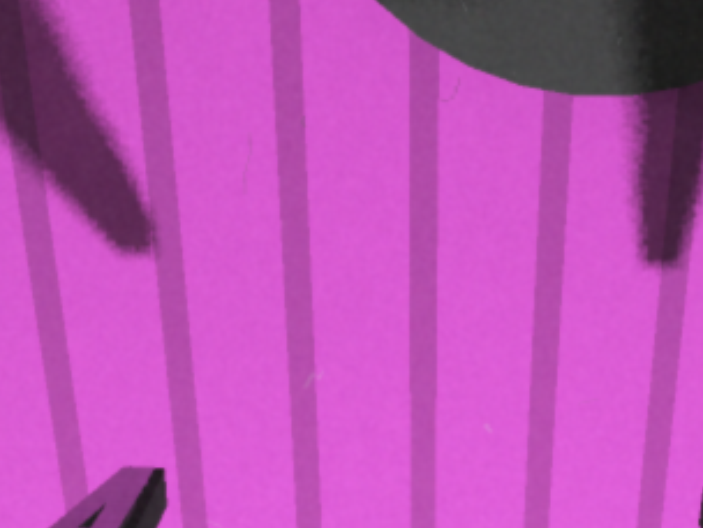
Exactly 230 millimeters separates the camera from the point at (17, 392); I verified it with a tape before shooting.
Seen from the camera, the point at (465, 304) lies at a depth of 214 millimeters.
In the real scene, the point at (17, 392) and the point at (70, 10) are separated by 82 millimeters, point to point.
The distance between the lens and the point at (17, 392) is 230 millimeters.
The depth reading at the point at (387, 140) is 203 millimeters.
